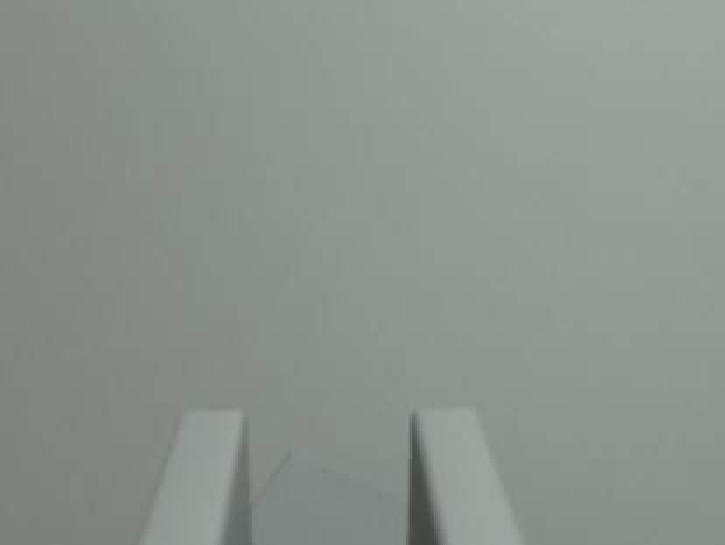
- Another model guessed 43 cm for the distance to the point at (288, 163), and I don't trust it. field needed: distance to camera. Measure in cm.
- roughly 30.8 cm
